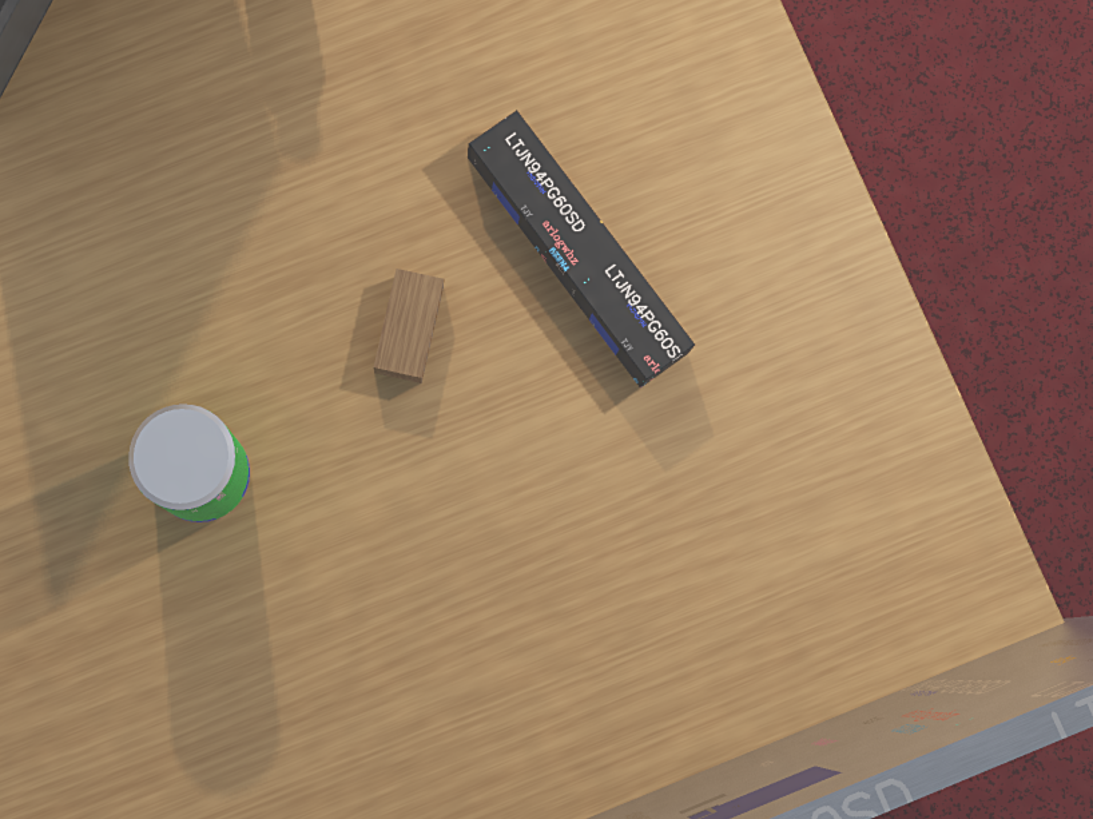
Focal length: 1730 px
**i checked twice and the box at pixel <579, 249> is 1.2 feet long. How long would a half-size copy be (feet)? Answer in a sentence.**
It works out to 0.6 feet.

